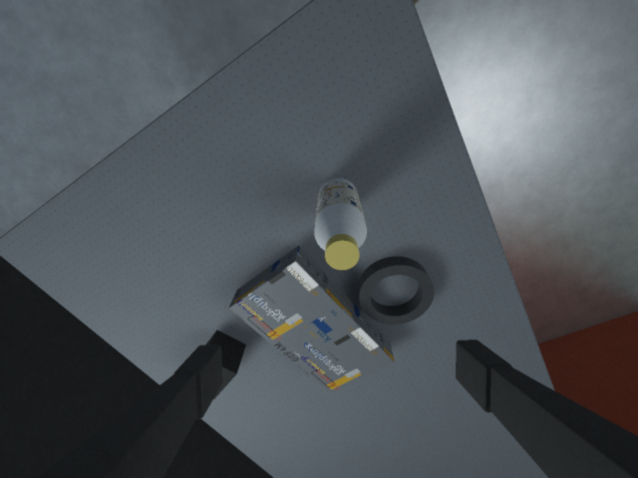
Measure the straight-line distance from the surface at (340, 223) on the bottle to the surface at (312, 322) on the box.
That's roughly 21.2 cm.

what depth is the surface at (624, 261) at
Approximately 119.4 cm.

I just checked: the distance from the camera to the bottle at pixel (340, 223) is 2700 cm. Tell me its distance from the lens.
Roughly 27.7 cm. The 2700 cm figure must have the wrong number or unit.

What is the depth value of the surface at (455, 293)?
About 45.9 cm.

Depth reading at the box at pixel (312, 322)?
43.7 cm, roughly.

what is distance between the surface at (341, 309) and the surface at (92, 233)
Around 37.5 cm, point to point.

